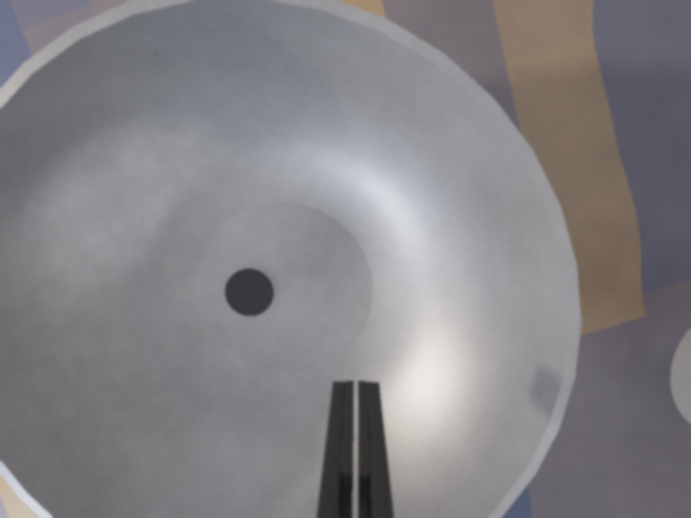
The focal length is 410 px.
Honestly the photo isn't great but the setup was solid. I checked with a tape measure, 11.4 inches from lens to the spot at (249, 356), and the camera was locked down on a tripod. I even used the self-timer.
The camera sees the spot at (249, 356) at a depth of 11.4 inches.
